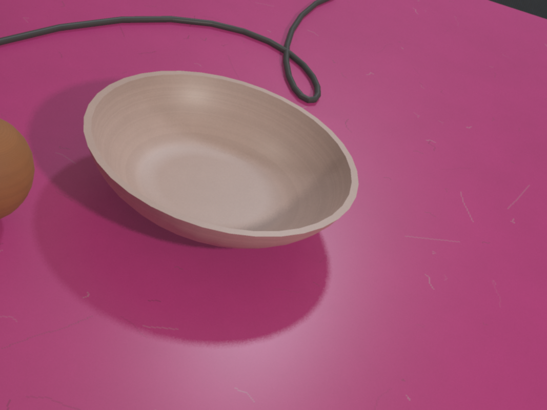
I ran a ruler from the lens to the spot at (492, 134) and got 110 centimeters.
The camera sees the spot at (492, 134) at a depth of 110 centimeters.
